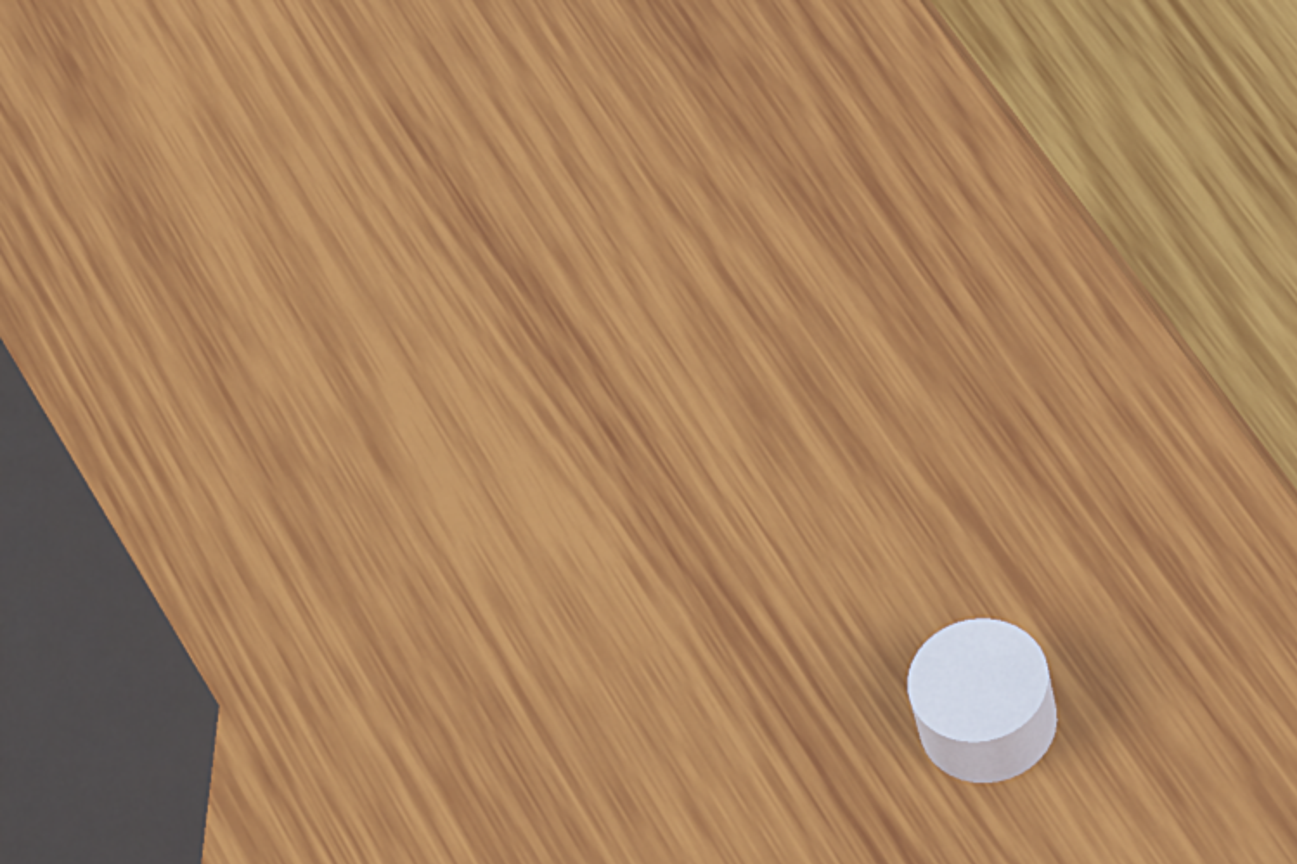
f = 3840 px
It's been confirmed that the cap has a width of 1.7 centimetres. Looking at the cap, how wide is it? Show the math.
Physical size: about 1.7 cm (from the question)
No estimate is needed, so the answer is 1.7 cm.
